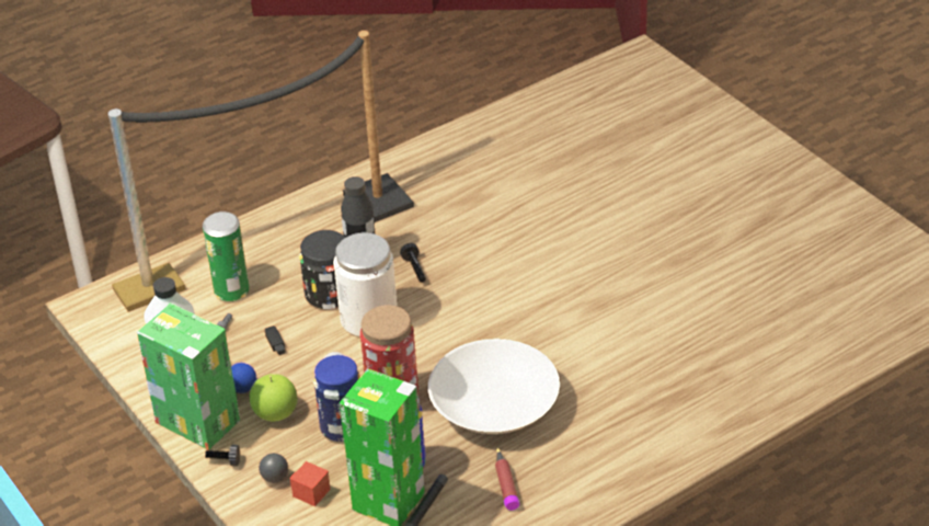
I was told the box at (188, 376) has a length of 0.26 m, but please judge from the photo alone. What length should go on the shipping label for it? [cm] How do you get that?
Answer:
Distance ≈ 257.9 cm
Opposite edges: (175, 306), (204, 447)
Apparent span = √((204 - 175)² + (447 - 306)²) = 144 px
Focal length ≈ 1930 px
True span = distance · apparent span / focal length = 257.9 · 144 / 1930 = 19.2 cm
